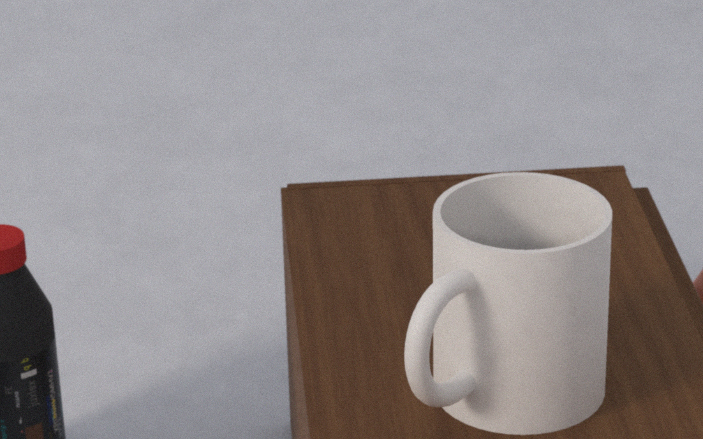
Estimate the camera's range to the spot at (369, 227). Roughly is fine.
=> Approx. 1.04 meters
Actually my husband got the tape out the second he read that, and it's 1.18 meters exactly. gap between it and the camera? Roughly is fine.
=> 1.18 meters
